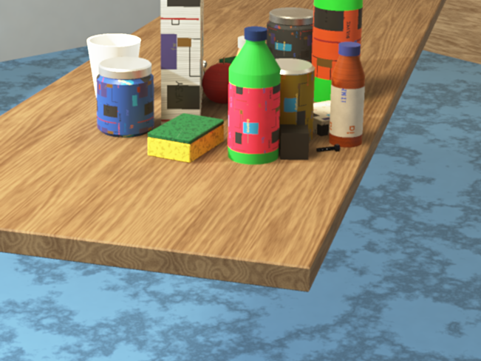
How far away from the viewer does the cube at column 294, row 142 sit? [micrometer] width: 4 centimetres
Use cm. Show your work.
Physical span ≈ 4.0 cm, as given
Opposite edges: (279, 142), (308, 142)
Span in the image = 308 − 279 = 29 px
Focal length ≈ 1120 px
Depth = focal length × physical span / span in the image = 1120 × 4.0 / 29 = 154.5 cm
